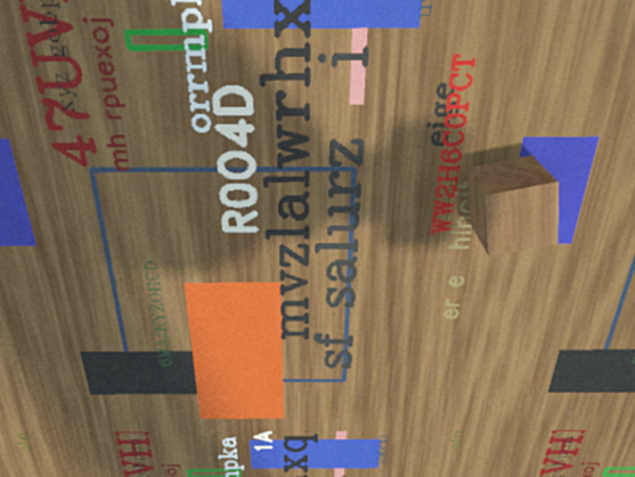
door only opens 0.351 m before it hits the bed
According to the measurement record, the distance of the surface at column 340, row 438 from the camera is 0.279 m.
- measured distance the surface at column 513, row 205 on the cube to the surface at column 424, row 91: 0.049 m
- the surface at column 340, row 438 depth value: 0.279 m
